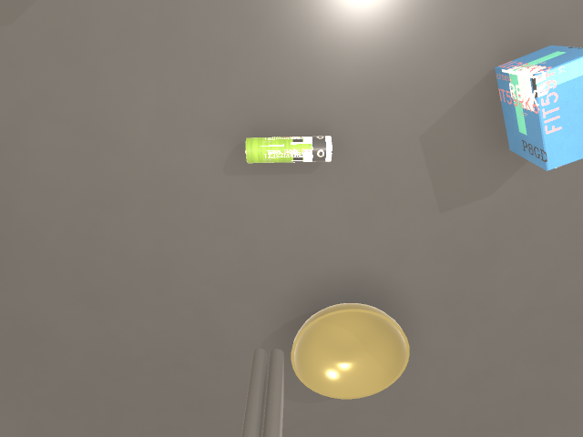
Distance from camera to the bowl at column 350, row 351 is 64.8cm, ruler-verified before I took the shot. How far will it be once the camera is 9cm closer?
It works out to 55.8cm.
